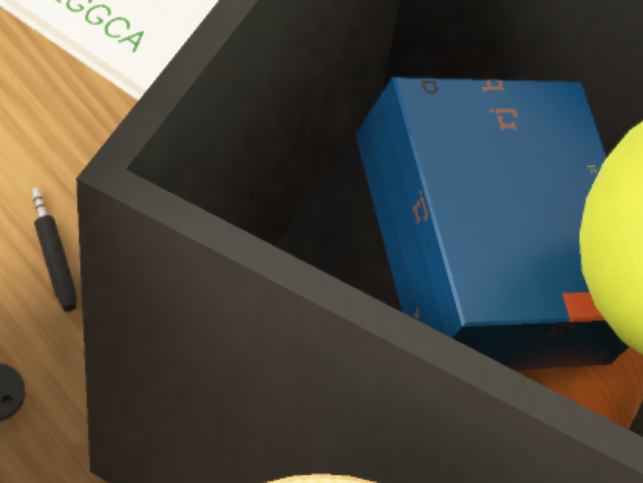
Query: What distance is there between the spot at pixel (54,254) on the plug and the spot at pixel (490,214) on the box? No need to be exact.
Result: The vector from the spot at pixel (54,254) on the plug to the spot at pixel (490,214) on the box has a length of 18 cm.
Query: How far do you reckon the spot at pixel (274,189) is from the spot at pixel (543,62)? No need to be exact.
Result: The direct distance between the spot at pixel (274,189) and the spot at pixel (543,62) works out to 11 cm.
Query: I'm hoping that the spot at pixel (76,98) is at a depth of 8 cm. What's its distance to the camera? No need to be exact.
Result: The distance between the lens and the spot at pixel (76,98) is 66 cm.
